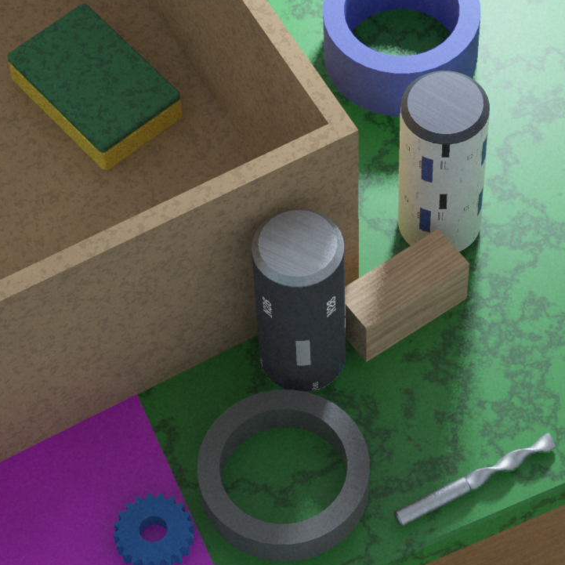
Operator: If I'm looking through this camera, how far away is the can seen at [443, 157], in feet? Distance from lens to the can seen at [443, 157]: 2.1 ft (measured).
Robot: 2.1 ft.
